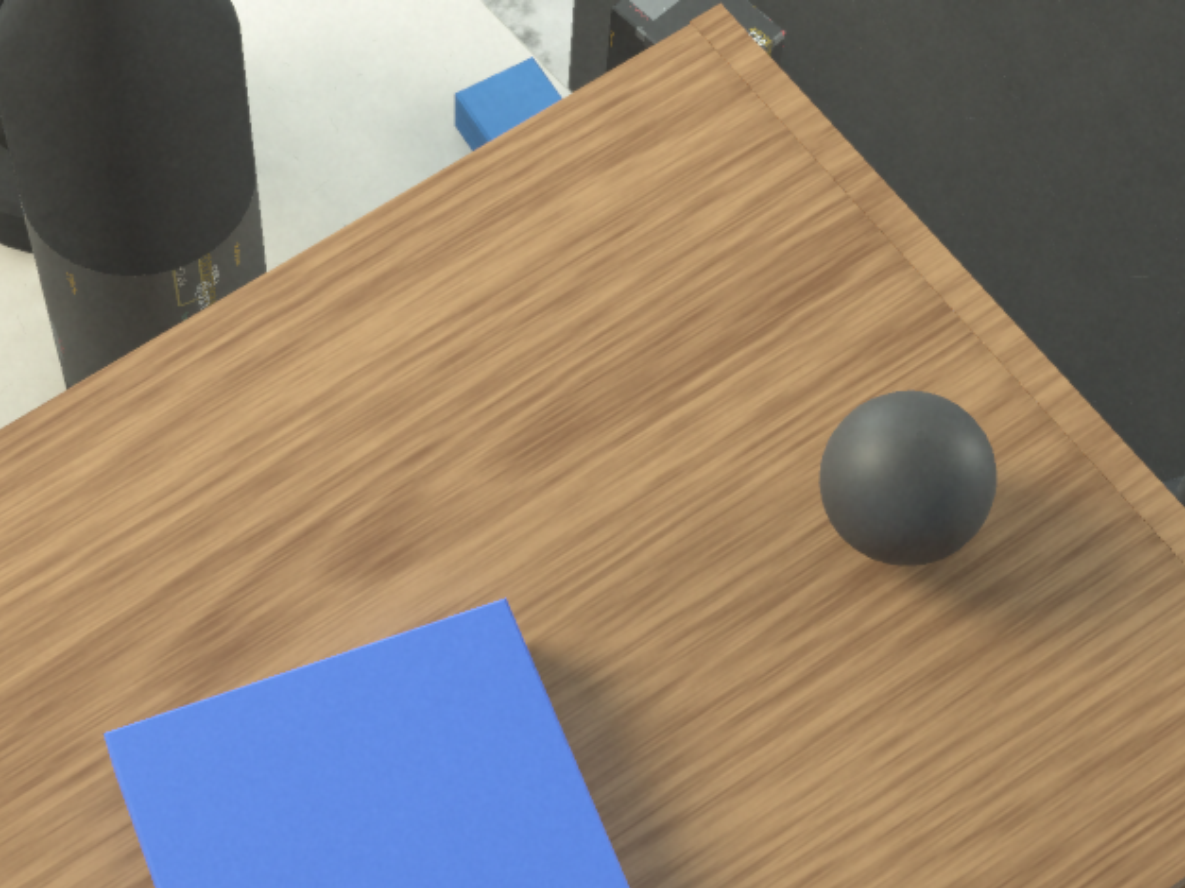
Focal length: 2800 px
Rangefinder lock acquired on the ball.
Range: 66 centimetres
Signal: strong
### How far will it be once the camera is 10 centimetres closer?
56 centimetres.

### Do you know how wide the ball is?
4.2 centimetres.

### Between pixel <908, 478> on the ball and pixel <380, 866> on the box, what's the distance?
15.4 centimetres.

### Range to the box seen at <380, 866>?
63.9 centimetres.

